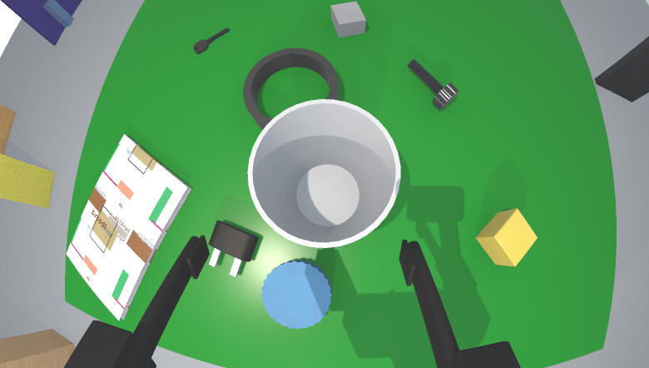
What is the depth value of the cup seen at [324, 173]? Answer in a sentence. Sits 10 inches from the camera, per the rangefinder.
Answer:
The camera is 10 inches from the cup seen at [324, 173].
